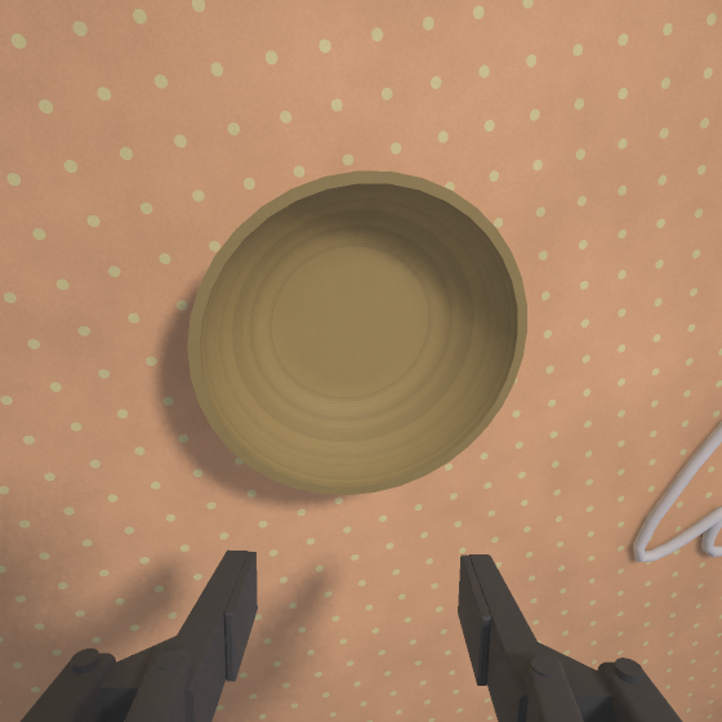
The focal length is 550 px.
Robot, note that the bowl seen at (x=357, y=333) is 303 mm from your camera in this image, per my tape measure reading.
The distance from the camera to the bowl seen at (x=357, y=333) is 303 mm.
